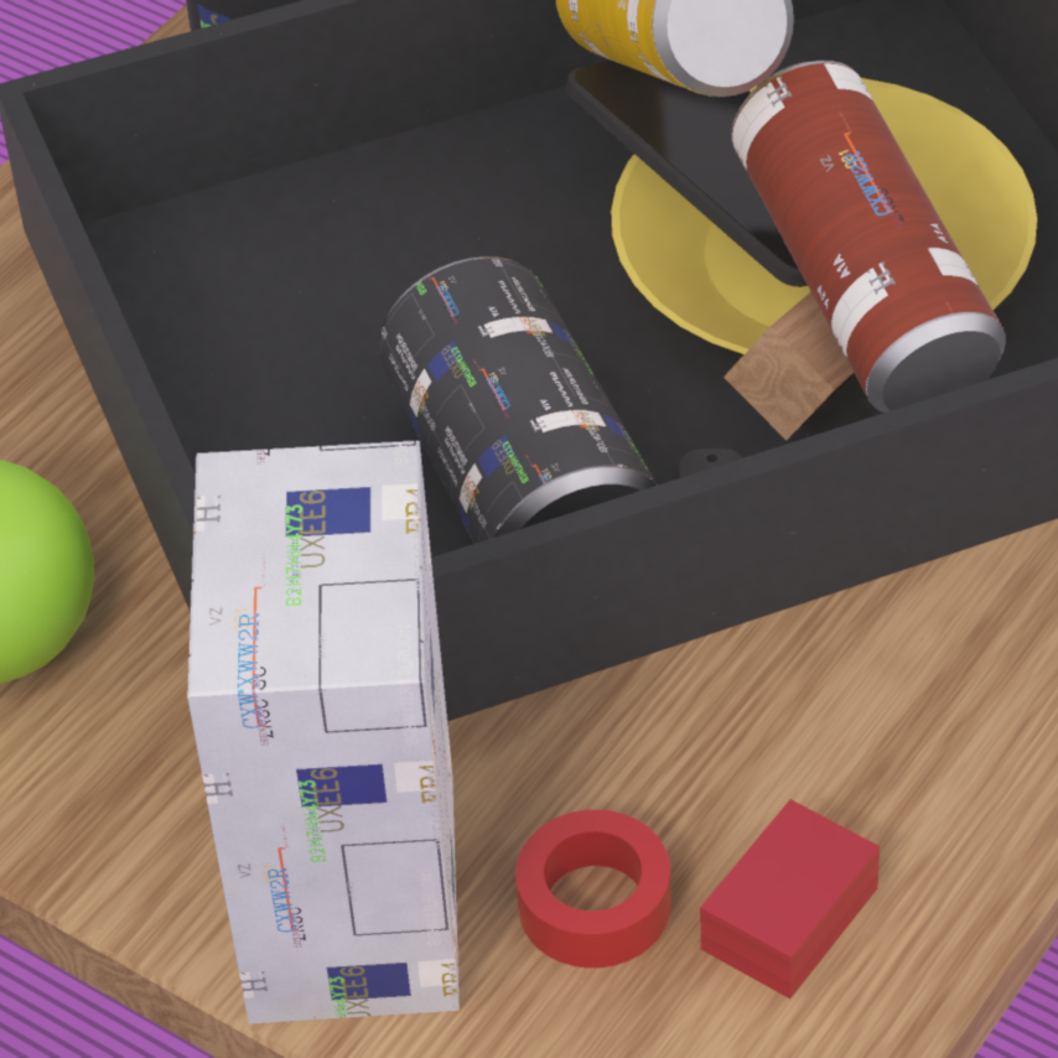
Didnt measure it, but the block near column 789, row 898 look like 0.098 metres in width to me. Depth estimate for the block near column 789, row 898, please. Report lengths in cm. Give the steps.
Real size: about 4.0 cm
Endpoints: (741, 859), (839, 936)
Apparent size = sqrt((839 - 741)^2 + (936 - 859)^2) = 125 px
Focal length: about 3440 px
Depth = focal length * real size / apparent size = 3440 * 4.0 / 125 = 110.1 cm
